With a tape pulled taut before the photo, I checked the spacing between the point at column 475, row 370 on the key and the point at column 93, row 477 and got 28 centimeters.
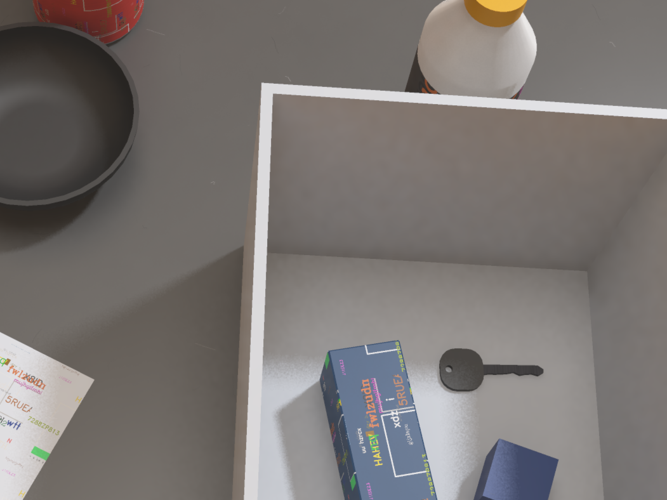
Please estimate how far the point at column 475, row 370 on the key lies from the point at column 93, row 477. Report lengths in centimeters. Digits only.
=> 28
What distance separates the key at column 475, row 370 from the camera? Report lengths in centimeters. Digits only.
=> 97.3
